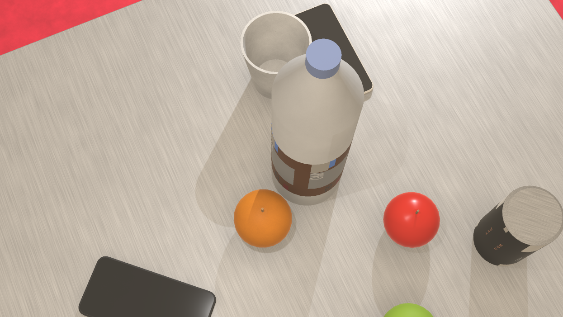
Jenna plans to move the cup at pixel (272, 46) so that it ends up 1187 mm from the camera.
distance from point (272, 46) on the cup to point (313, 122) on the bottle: 293 mm.
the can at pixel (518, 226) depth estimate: 732 mm.
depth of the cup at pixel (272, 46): 900 mm.
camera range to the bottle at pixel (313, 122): 632 mm.
